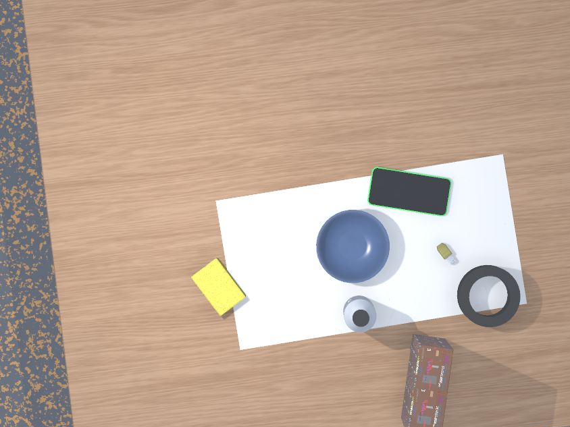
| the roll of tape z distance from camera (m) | 3.06 |
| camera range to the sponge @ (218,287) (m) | 3.07 |
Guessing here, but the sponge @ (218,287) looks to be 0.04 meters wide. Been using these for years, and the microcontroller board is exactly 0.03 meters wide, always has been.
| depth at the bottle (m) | 2.93 |
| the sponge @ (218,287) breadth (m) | 0.06 |
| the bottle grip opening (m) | 0.06 |
